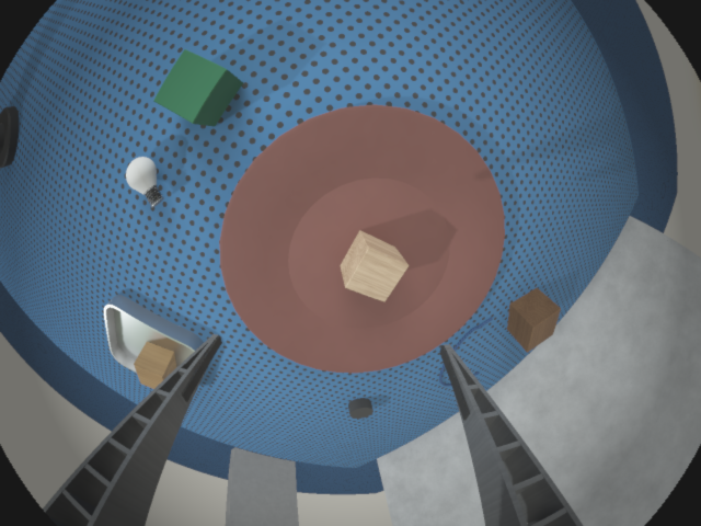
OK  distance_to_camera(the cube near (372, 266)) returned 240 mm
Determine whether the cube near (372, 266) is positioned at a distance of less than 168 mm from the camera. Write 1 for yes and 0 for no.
0

